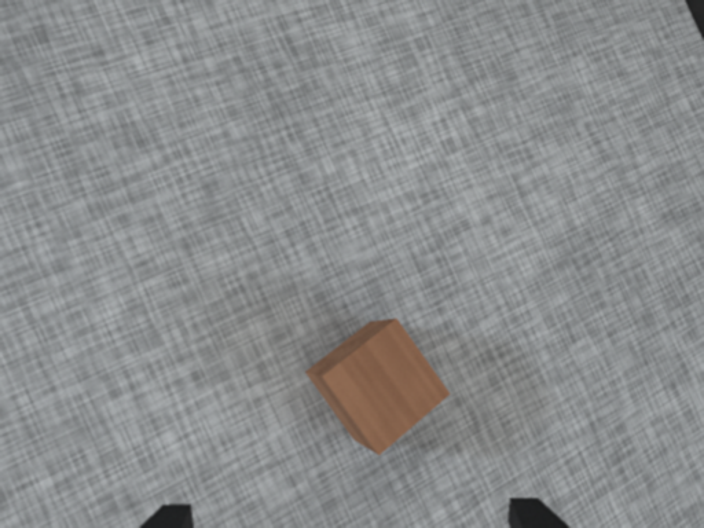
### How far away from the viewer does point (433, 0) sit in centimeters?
23.4 cm

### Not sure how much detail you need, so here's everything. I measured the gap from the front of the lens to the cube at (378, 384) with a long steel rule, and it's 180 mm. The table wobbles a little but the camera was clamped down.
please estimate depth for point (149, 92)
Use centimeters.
20.3 cm

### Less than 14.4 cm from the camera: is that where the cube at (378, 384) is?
No

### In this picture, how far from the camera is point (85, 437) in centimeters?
18.4 cm

